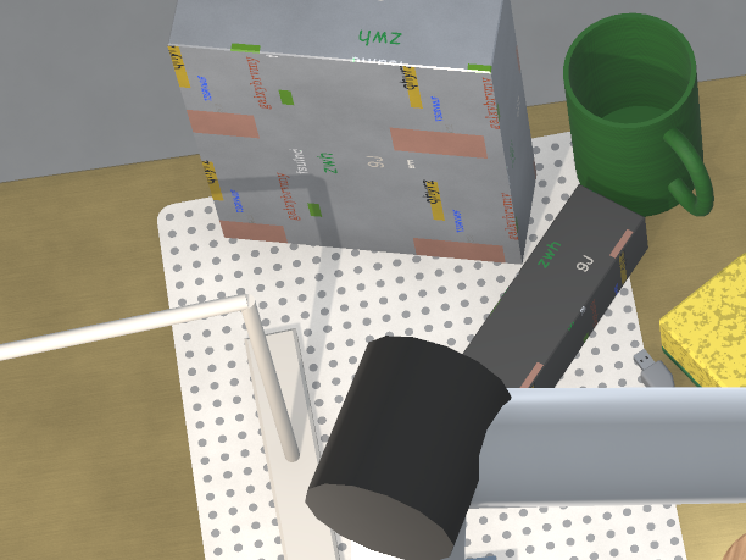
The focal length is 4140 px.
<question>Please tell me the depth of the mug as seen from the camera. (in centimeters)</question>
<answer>Roughly 243 centimetres</answer>
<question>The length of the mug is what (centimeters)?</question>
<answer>Roughly 12 centimetres</answer>
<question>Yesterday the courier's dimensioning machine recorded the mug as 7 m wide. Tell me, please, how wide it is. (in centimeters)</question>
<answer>I think there's been a mix-up: it looks like 7 centimetres, not 7 m.</answer>
